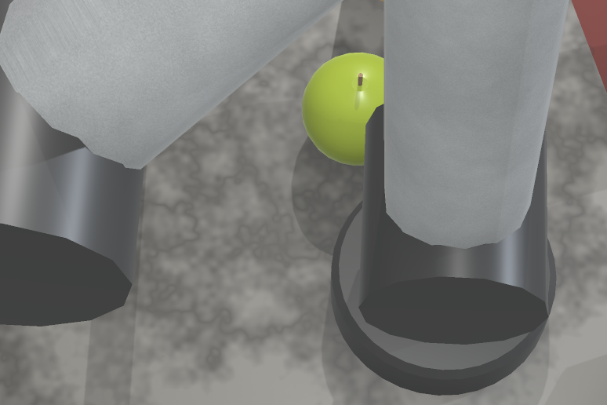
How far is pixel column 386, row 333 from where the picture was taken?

88.7 cm

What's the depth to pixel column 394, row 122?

71.1 cm

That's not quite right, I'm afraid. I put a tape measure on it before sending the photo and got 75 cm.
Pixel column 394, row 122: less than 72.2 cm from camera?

no

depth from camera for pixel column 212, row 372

96.5 cm

